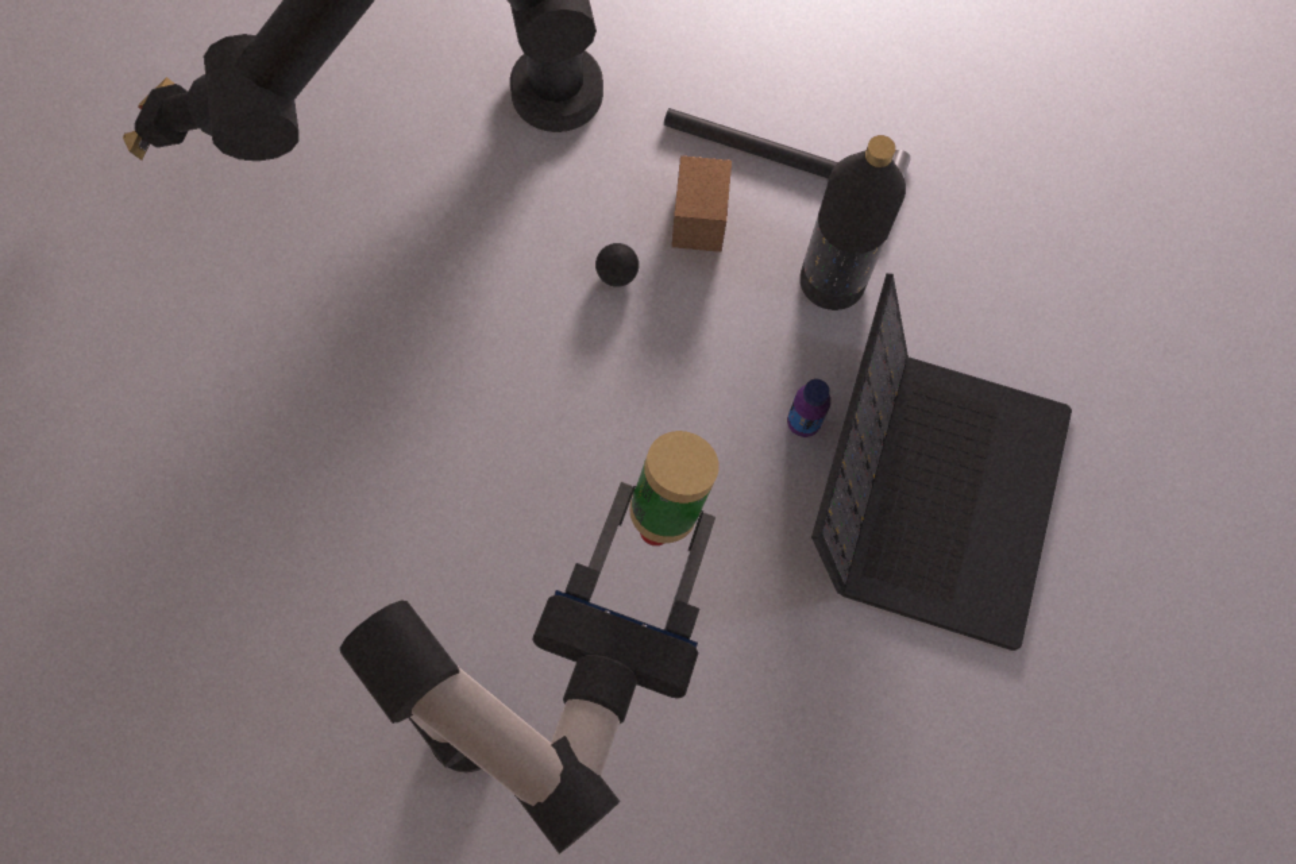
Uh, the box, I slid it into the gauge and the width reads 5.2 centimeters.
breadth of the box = 5.2 centimeters
